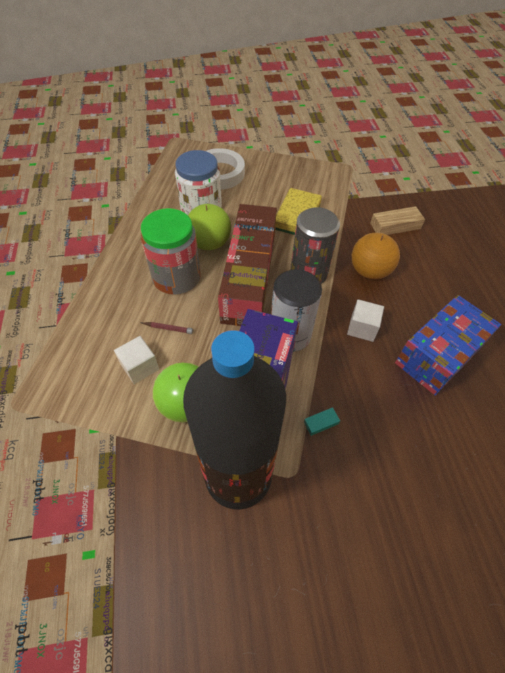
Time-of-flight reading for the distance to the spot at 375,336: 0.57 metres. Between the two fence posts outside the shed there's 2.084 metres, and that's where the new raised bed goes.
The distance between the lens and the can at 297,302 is 0.47 metres.
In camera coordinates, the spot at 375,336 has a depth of 0.57 metres.
